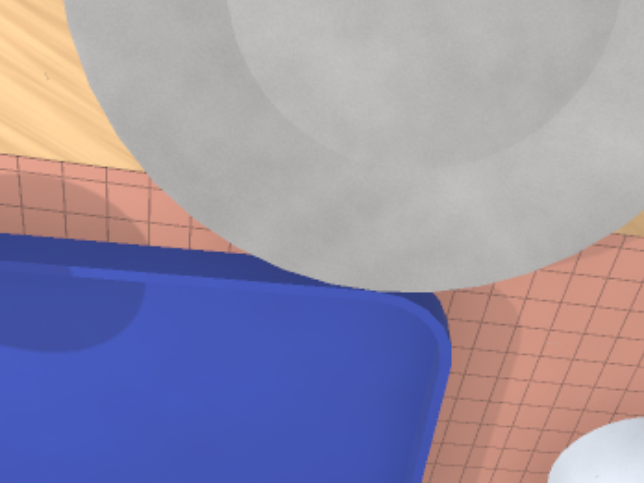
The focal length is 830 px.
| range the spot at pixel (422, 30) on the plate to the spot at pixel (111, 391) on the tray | 218 mm |
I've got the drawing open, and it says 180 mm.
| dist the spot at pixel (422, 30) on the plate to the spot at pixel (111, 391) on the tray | 180 mm |
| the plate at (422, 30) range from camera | 235 mm |
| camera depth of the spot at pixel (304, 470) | 346 mm |
